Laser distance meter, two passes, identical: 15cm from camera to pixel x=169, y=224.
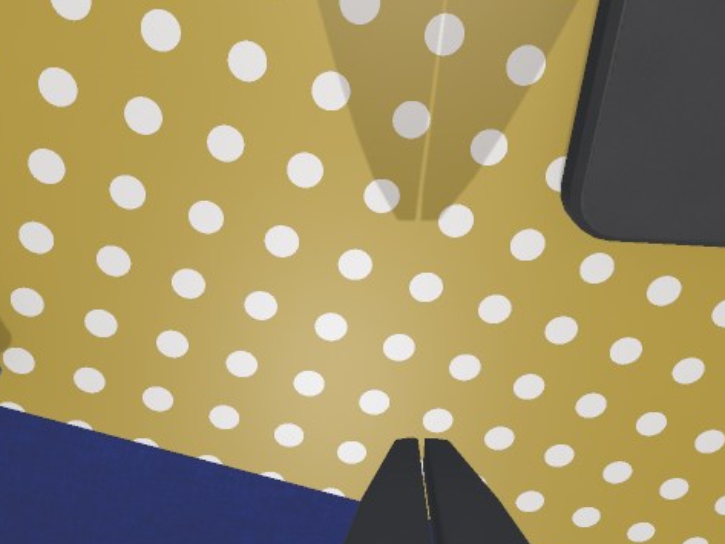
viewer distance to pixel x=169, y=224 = 15cm
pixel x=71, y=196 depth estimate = 15cm
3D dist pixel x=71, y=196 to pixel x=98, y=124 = 2cm
